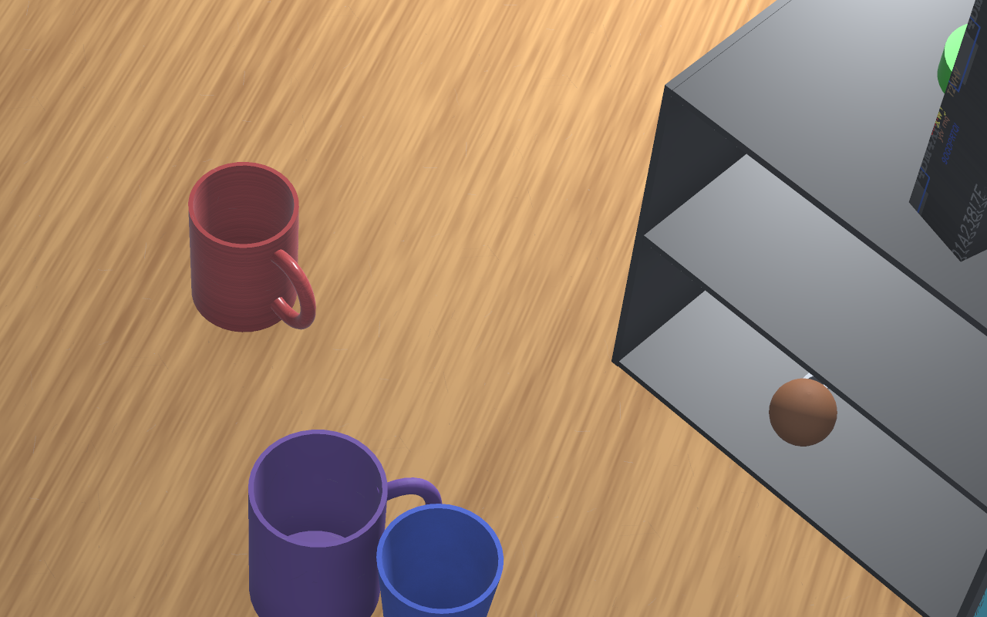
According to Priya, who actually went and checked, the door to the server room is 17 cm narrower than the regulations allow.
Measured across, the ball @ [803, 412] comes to 4 cm.
